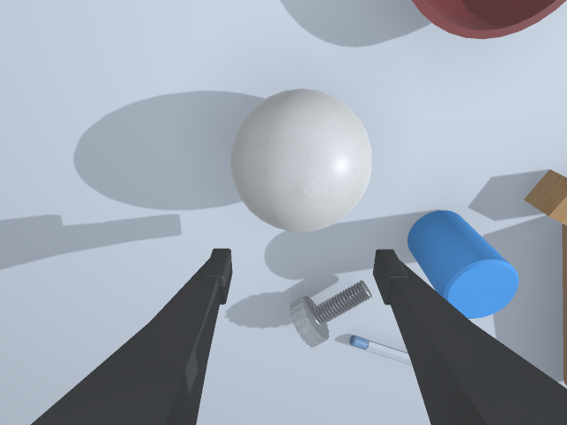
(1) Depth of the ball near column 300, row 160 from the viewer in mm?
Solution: 126 mm.
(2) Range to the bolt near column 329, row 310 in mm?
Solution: 211 mm.
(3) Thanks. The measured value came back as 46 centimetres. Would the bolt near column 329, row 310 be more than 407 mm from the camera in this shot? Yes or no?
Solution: Yes.
